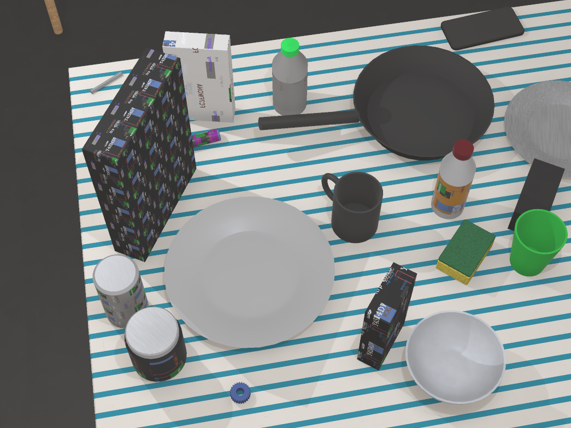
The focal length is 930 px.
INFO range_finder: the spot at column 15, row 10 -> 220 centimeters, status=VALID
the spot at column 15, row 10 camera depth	220 centimeters
